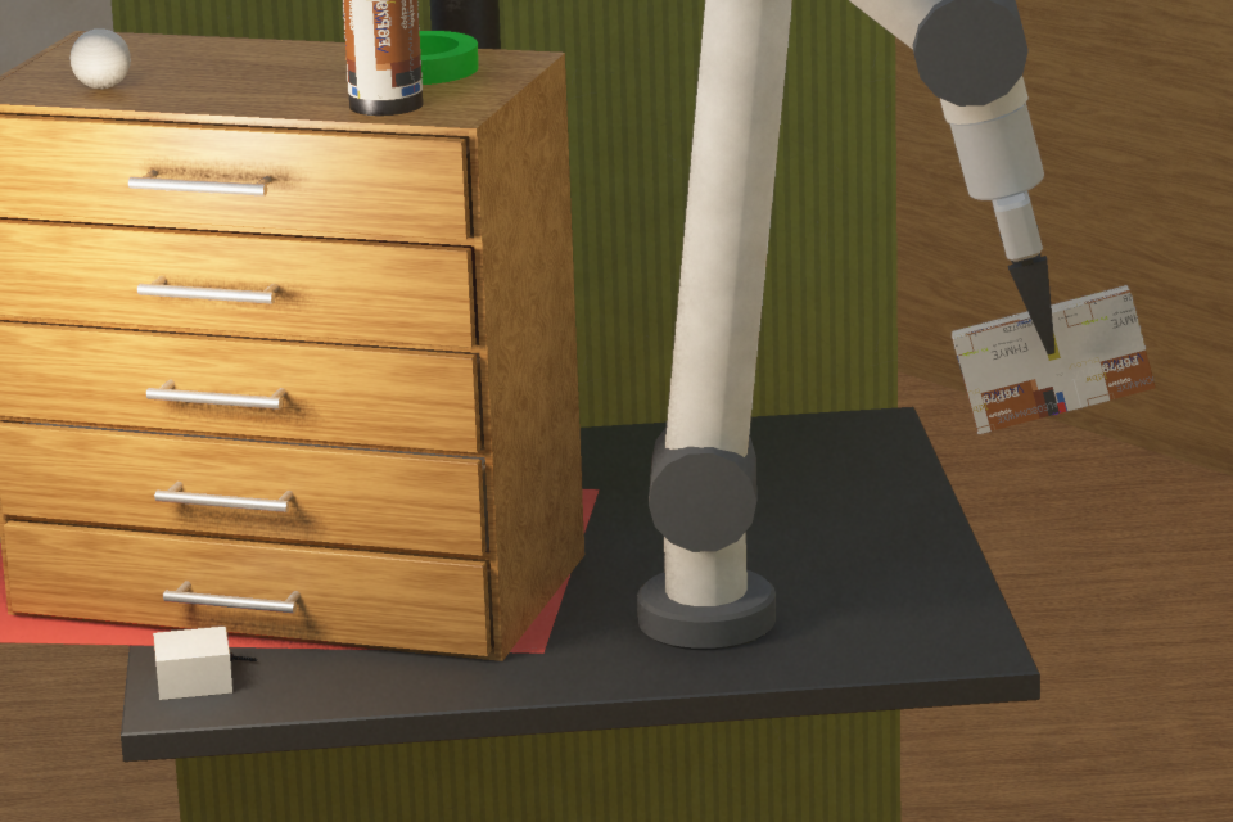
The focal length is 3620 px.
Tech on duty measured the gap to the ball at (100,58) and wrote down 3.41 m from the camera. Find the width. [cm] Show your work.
Depth ~ 341.0 cm (your figure)
Edges: (71, 58), (130, 58)
Apparent size = 130 - 71 = 59 px
Real size = depth * apparent size / focal length = 341.0 * 59 / 3620 = 5.6 cm
